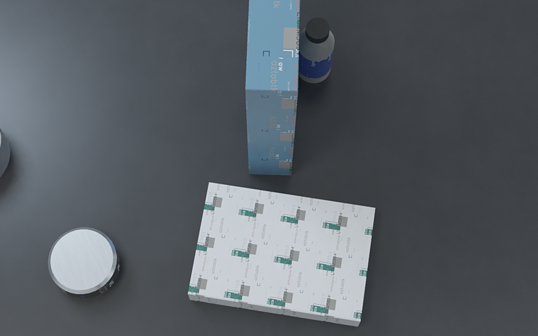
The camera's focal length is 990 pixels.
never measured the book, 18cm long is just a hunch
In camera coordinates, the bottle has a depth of 126cm.
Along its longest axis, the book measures 21.1cm.
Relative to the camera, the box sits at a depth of 104.3cm.
